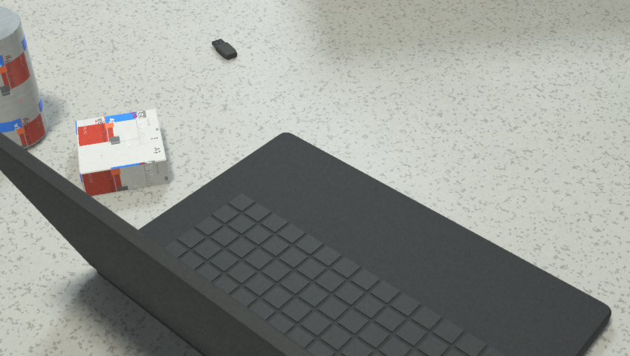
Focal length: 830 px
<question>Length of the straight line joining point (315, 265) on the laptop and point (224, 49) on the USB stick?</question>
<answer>0.336 m</answer>
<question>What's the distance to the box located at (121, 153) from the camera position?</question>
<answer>0.726 m</answer>
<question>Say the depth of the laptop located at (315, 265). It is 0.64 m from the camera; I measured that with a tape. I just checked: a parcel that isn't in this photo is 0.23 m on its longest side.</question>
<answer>0.64 m</answer>
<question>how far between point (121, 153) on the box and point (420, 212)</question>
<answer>0.263 m</answer>
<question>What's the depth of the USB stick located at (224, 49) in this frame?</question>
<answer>0.886 m</answer>
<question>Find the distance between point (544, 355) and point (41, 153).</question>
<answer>0.477 m</answer>
